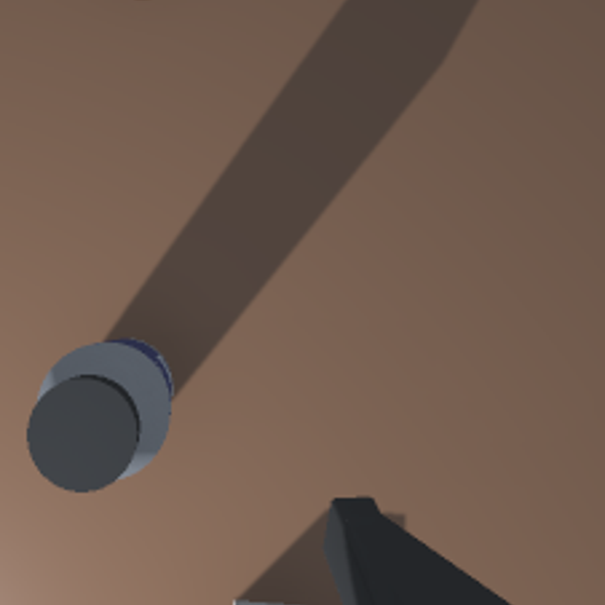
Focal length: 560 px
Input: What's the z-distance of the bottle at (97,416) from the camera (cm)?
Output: 14.4 cm
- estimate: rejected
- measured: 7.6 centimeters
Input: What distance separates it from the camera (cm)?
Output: 7.6 cm
